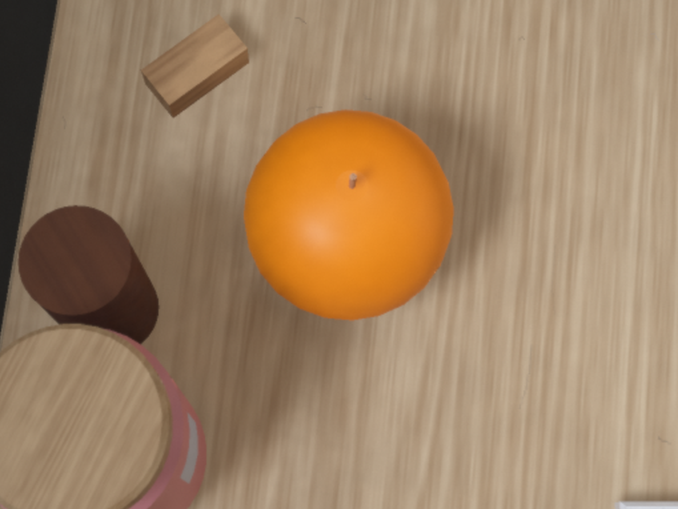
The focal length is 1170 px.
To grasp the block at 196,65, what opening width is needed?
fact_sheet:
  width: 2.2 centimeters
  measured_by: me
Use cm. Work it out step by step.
Real size = 2.2 cm, as given
Answer: 2.2 cm
